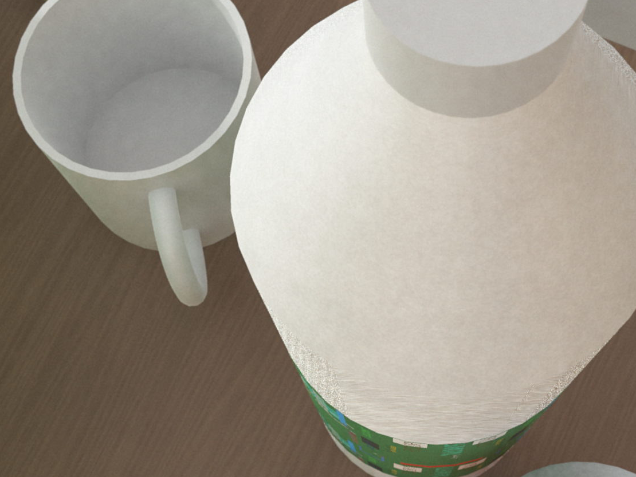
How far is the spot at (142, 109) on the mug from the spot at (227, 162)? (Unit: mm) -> about 93 mm
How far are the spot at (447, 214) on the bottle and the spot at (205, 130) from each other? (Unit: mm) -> about 314 mm
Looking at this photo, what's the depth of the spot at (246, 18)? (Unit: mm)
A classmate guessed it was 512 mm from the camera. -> about 489 mm
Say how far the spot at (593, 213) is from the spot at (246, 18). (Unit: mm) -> about 335 mm
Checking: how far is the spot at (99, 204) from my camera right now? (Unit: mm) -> about 411 mm
